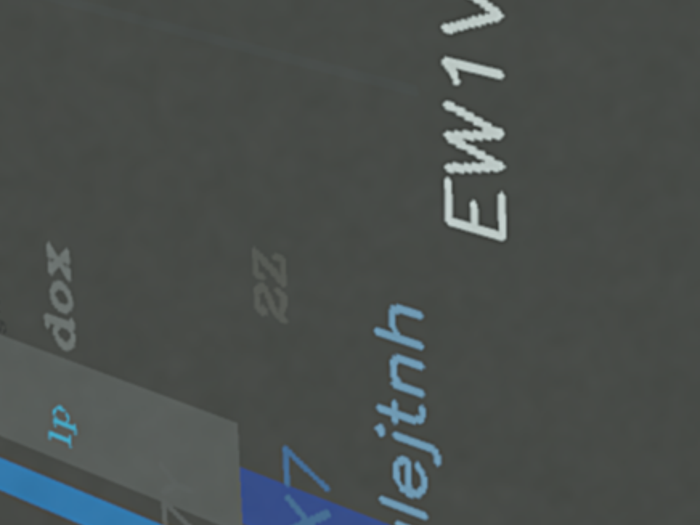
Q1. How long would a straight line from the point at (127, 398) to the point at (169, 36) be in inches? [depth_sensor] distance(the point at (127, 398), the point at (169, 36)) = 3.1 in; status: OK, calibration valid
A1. 3.1 in

